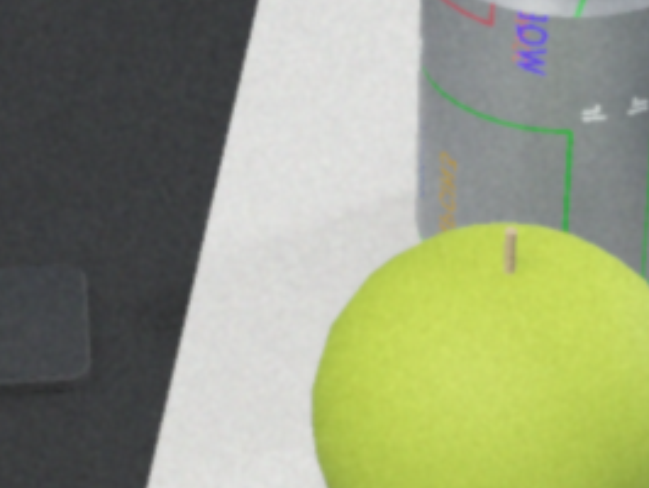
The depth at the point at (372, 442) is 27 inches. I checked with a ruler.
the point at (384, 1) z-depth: 36 inches
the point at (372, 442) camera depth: 27 inches
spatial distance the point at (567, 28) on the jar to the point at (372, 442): 5 inches
